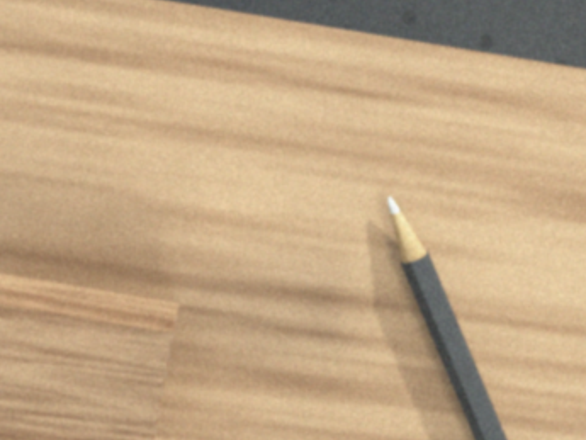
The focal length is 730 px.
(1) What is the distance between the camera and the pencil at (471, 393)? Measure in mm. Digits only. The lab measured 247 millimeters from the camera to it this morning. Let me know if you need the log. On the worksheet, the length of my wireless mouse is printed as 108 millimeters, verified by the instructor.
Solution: 247
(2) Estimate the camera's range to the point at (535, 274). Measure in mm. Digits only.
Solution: 253
